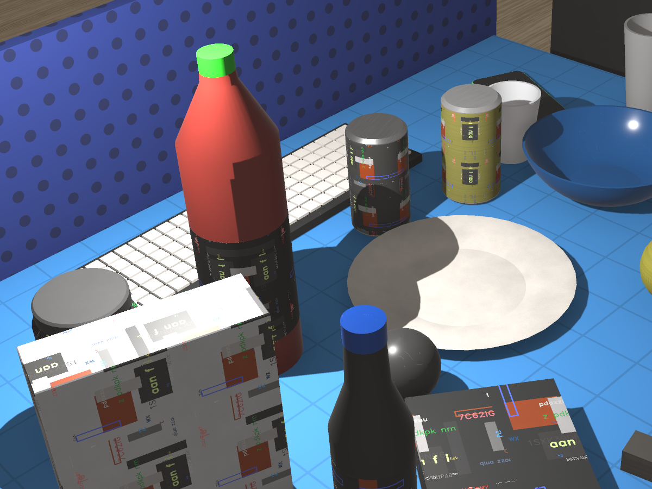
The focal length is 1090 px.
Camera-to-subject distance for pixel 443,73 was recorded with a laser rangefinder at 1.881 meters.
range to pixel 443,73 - 1.881 meters
